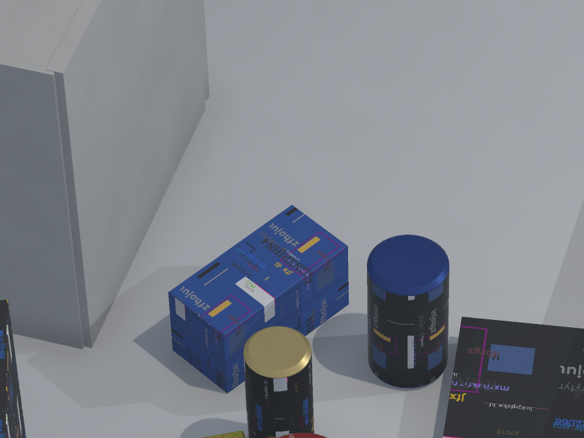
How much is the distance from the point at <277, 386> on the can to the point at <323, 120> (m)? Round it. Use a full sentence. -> Measured point to point, the point at <277, 386> on the can and the point at <323, 120> are 0.4 m apart.
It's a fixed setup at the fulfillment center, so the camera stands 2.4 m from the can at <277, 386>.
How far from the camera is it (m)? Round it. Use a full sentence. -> The camera is separated from the can at <277, 386> by 2.4 m.
